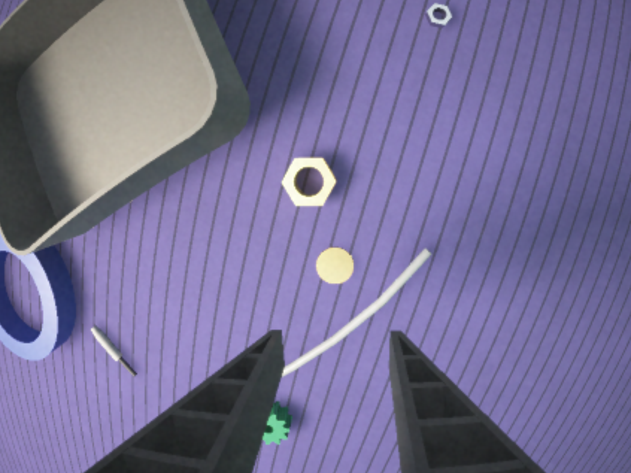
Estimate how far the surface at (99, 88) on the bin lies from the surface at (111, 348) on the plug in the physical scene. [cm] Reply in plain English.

My estimate is 18.4 centimeters.

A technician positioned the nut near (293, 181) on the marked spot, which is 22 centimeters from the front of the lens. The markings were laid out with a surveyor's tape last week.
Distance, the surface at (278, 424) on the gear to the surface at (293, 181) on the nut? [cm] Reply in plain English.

17 centimeters

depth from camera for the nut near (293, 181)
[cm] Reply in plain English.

The camera is 22 centimeters from the nut near (293, 181).

